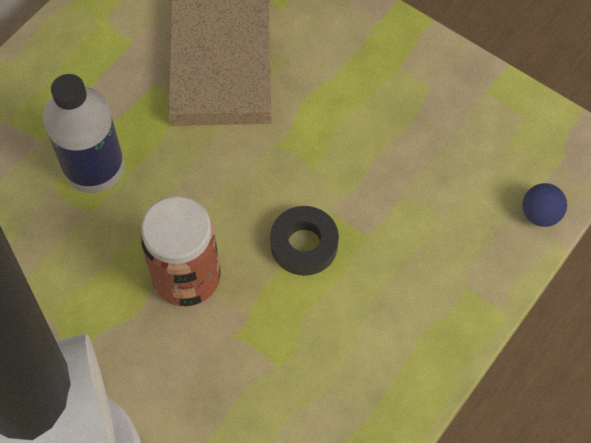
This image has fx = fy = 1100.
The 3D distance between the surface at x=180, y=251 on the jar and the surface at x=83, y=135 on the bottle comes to 15.3 centimetres.
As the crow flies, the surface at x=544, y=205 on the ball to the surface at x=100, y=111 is 42.8 centimetres.
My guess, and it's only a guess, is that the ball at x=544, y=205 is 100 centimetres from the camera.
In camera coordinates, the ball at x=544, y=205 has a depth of 104.9 centimetres.
